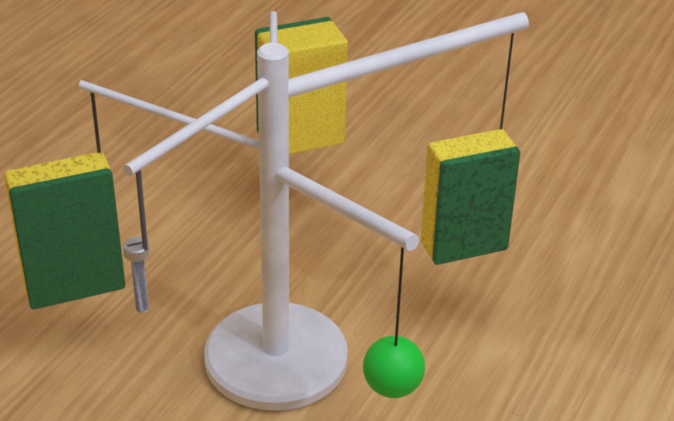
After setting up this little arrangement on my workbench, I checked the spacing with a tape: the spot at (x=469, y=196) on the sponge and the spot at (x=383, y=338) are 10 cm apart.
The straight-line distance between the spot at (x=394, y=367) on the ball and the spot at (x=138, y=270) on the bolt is 13 cm.
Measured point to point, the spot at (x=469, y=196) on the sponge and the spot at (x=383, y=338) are 10 cm apart.
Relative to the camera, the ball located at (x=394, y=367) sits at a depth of 59 cm.
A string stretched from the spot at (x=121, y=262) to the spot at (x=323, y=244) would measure 16 cm.
